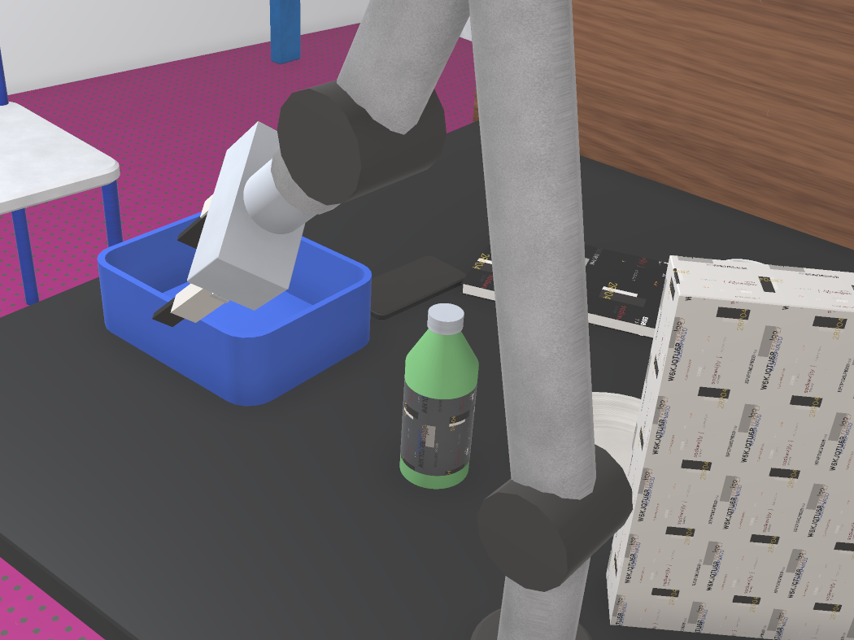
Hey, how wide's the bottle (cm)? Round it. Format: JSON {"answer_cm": 6}
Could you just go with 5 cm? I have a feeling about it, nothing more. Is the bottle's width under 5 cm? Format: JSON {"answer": false}
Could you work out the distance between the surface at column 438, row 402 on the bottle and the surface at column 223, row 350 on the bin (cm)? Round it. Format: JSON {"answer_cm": 24}
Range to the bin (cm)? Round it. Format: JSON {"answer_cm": 99}
